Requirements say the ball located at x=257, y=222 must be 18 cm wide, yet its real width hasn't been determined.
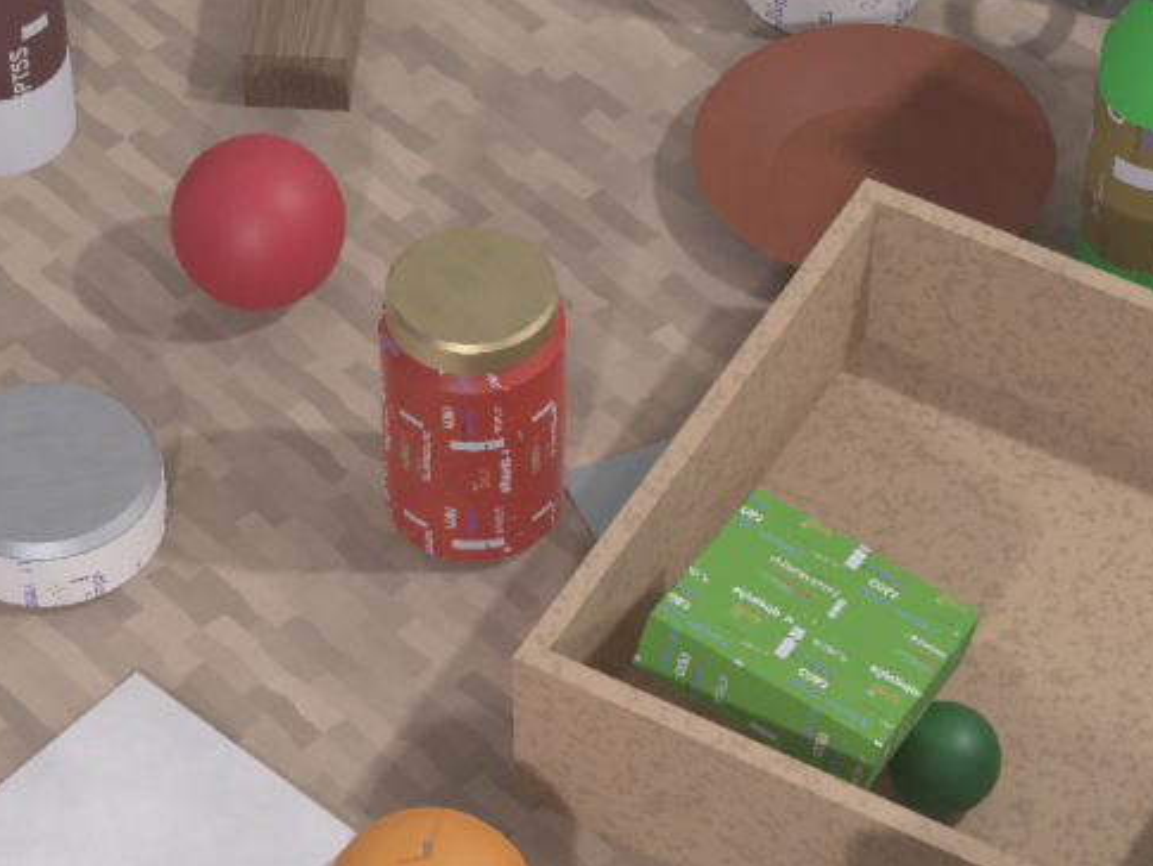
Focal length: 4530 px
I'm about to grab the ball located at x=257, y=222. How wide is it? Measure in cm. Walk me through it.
Distance: about 169.0 cm
Endpoints: (194, 159), (319, 283)
Size in pixels = sqrt((319 - 194)^2 + (283 - 159)^2) = 176 px
Real size = distance * size in pixels / focal length = 169.0 * 176 / 4530 = 6.6 cm
